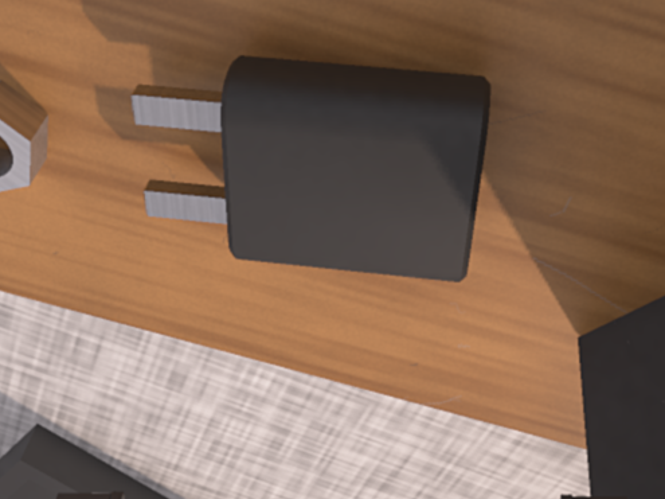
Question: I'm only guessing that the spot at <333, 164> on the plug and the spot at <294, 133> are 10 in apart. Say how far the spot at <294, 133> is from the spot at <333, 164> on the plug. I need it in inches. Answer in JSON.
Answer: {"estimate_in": 0.4}

